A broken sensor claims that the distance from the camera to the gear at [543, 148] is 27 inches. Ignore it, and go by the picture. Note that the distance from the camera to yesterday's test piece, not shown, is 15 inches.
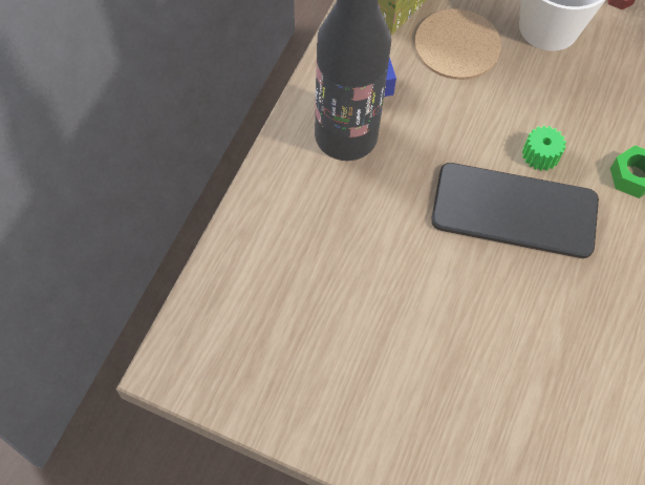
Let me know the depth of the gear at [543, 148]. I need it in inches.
About 31.9 inches.
